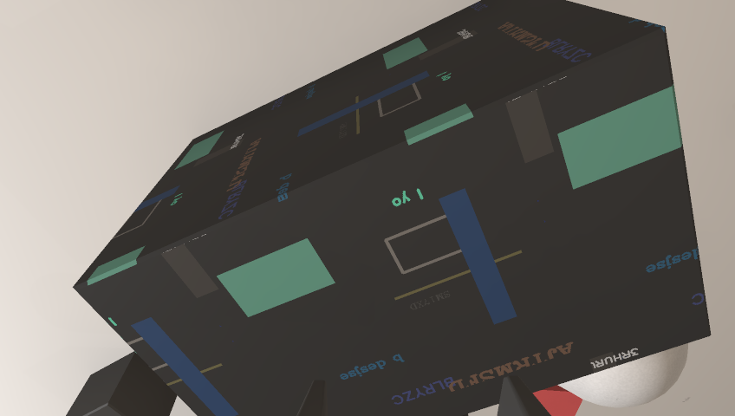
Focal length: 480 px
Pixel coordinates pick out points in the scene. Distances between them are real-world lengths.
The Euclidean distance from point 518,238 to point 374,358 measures 4.5 centimetres.
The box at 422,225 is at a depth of 9.8 centimetres.
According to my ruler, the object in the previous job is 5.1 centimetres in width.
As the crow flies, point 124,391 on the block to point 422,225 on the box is 18.8 centimetres.
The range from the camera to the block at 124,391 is 21.7 centimetres.
